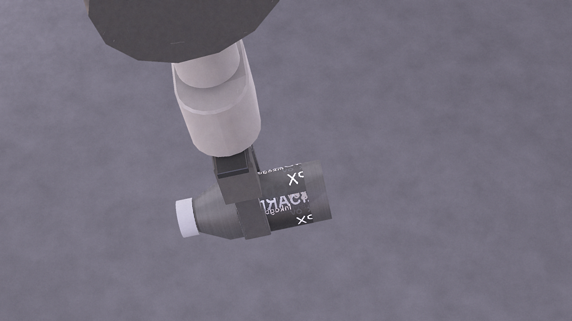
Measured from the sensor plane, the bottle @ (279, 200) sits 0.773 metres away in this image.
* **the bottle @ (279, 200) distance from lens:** 0.773 metres
